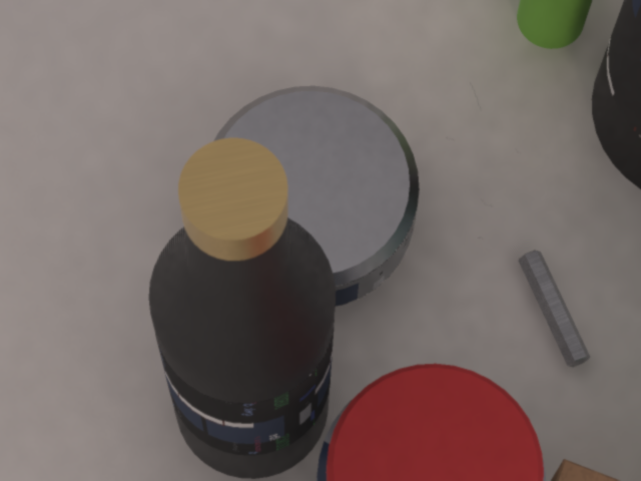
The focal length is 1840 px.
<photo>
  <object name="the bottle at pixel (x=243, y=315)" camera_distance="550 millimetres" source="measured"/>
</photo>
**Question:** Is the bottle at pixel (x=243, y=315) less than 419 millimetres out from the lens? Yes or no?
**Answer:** No

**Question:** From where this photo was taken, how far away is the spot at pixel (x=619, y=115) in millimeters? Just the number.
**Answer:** 721

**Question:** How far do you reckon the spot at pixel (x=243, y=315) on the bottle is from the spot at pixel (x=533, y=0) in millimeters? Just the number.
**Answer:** 251

